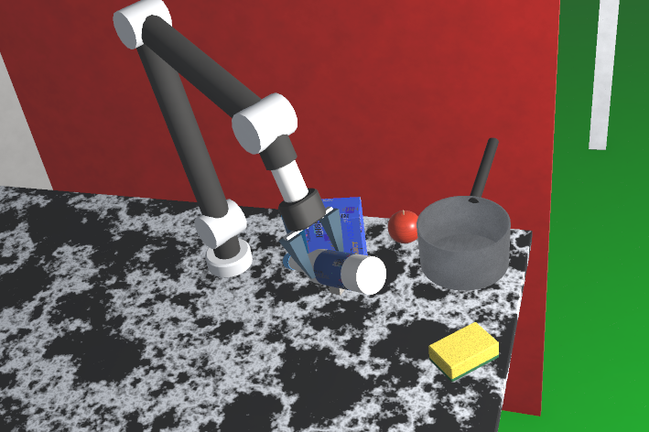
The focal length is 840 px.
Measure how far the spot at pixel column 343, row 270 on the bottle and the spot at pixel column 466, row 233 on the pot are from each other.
A straight line from the spot at pixel column 343, row 270 on the bottle to the spot at pixel column 466, row 233 on the pot would be 0.44 m long.
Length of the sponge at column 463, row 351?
The longest visible dimension of the sponge at column 463, row 351 is 0.1 m.
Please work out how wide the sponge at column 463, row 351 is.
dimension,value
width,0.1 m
The width across the sponge at column 463, row 351 works out to 0.1 m.
